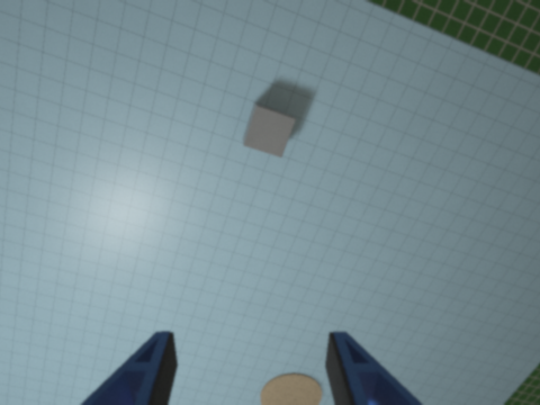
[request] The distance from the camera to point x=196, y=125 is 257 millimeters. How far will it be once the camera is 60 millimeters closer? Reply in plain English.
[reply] It works out to 197 millimeters.
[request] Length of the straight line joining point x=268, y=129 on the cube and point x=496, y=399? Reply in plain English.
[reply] As the crow flies, point x=268, y=129 on the cube to point x=496, y=399 is 455 millimeters.
